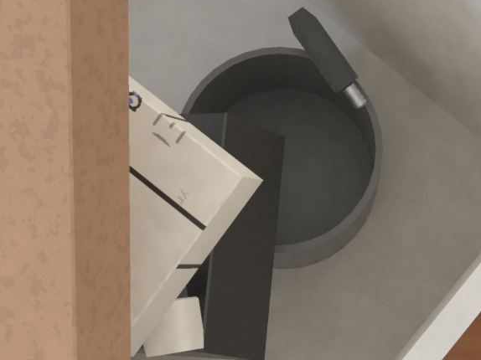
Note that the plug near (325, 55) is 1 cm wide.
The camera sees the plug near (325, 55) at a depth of 57 cm.
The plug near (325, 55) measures 1 cm across.
